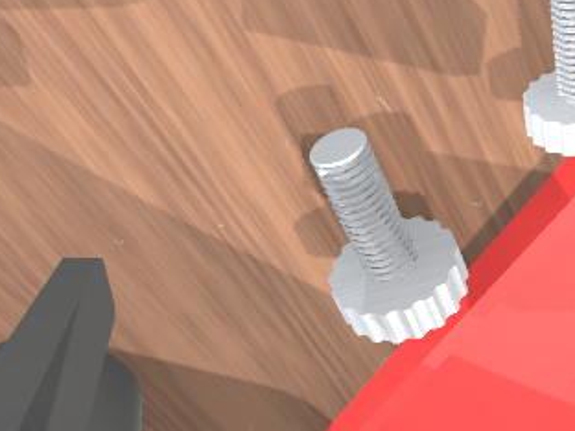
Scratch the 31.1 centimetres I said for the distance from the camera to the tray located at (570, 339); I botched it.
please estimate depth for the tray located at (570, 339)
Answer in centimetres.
24.7 centimetres
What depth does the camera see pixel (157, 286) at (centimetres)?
24 centimetres
